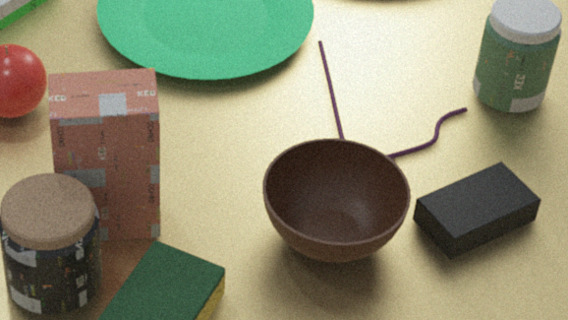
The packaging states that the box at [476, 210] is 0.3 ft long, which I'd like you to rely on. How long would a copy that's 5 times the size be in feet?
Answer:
1.5 ft.
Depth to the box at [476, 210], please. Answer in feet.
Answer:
3.4 ft.
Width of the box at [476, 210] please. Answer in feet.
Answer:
0.2 ft.
